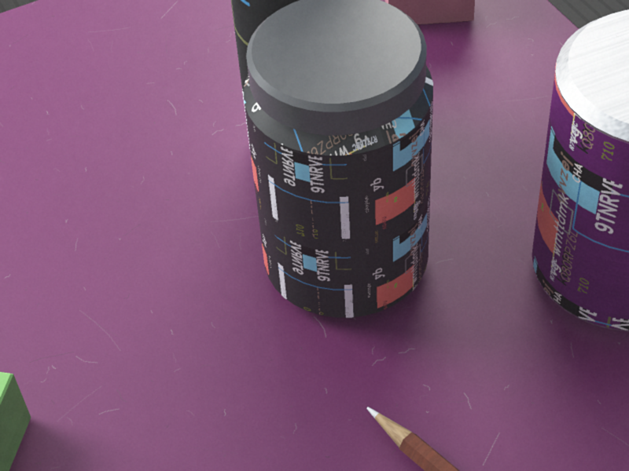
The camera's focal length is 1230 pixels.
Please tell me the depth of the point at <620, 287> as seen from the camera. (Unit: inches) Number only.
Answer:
18.4
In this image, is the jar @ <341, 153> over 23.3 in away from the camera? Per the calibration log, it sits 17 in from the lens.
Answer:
No
